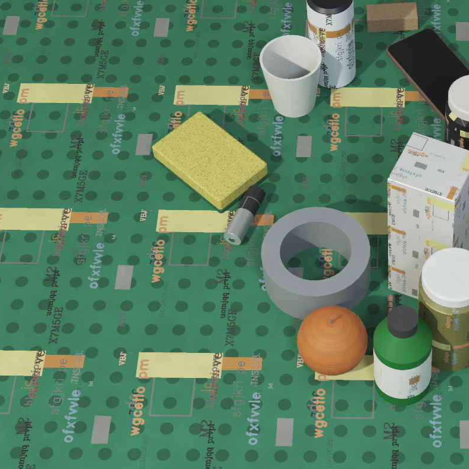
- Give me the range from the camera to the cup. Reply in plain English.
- 1.71 meters.
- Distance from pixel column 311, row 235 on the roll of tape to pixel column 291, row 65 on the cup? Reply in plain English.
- Around 0.24 meters, point to point.
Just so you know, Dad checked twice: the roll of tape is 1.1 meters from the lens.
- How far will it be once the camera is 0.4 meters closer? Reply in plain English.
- That comes to 0.7 meters.
